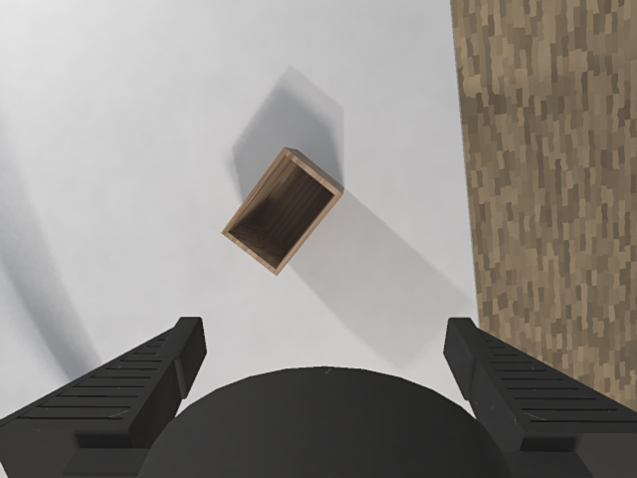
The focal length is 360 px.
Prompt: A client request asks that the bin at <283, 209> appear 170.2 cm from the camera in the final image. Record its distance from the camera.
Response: 40 cm

